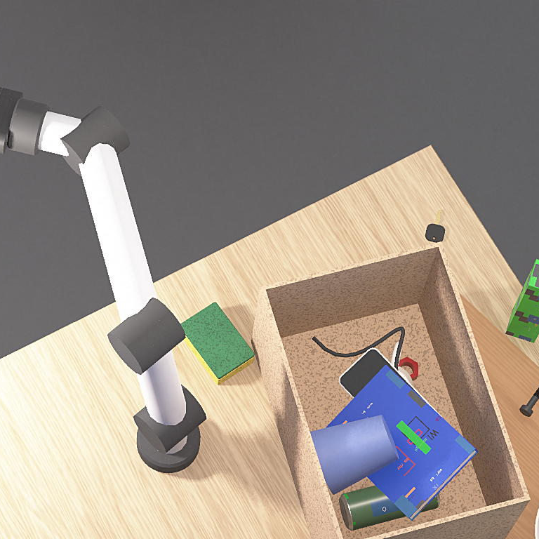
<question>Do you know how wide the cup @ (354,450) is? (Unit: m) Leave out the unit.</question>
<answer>0.1</answer>
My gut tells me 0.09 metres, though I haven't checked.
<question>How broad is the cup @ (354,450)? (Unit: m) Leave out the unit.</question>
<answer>0.1</answer>
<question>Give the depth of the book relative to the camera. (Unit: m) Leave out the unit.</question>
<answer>2.89</answer>
